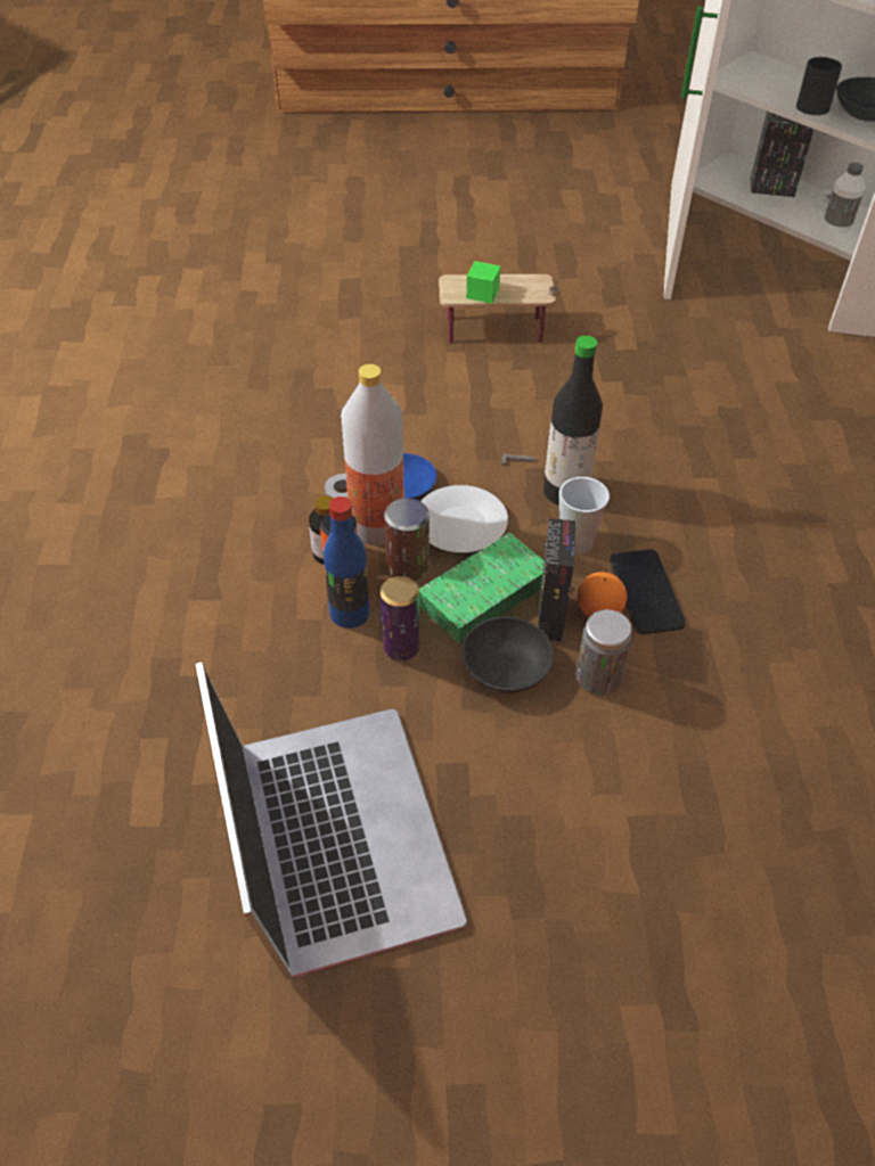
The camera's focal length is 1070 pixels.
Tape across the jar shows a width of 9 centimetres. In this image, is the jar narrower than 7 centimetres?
no
